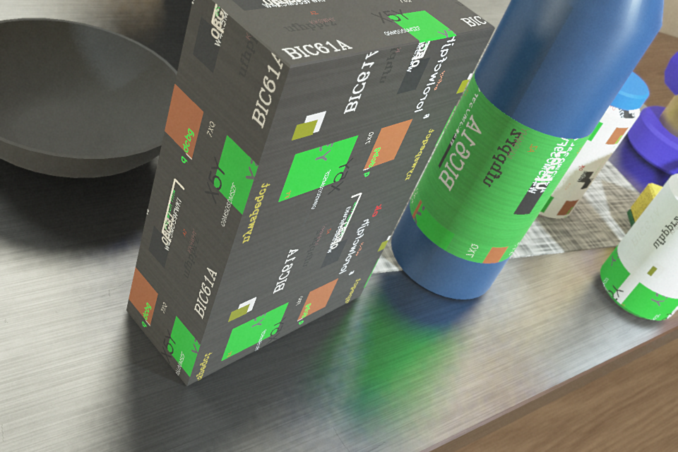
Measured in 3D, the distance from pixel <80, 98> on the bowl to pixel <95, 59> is 4 cm.
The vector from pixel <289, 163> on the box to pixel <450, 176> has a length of 19 cm.
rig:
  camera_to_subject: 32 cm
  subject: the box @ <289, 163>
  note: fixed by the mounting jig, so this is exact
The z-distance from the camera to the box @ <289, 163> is 32 cm.
